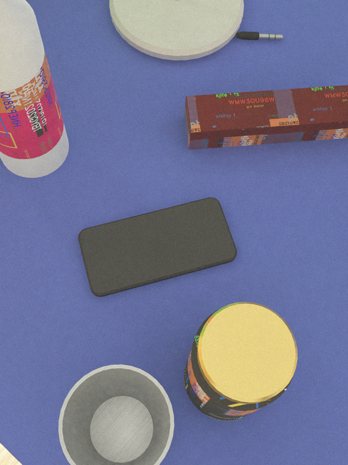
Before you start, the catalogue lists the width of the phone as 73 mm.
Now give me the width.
It's 73 mm.

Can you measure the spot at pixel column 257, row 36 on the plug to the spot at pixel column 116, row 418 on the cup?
Straight line: 463 mm.

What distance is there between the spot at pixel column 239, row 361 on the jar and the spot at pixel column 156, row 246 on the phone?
It comes to 200 mm.

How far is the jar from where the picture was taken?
385 mm.

